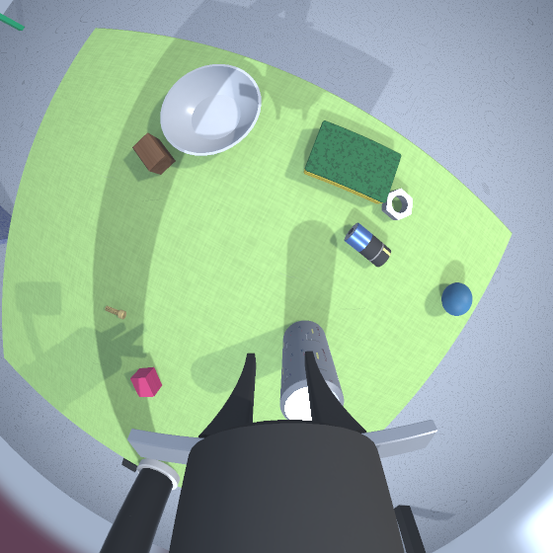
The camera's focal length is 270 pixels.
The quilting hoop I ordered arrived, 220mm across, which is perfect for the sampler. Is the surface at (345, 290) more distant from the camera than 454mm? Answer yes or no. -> no
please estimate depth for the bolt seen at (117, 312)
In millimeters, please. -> 323mm
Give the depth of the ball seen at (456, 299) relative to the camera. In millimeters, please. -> 270mm
